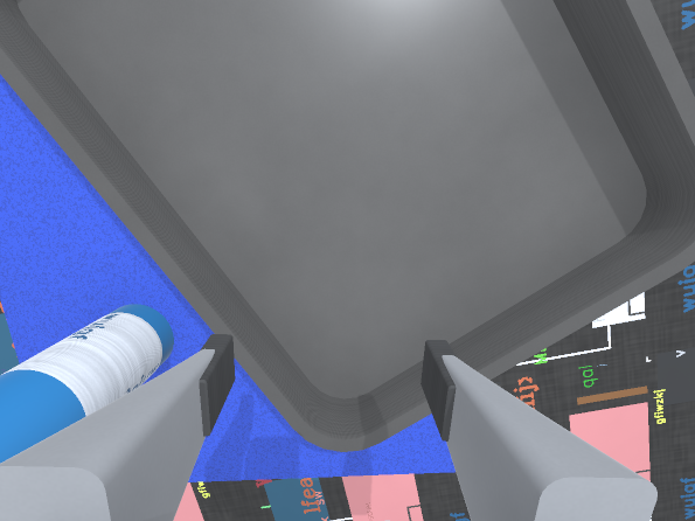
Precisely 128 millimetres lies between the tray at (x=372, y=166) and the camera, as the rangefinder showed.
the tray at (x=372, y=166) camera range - 128 millimetres.
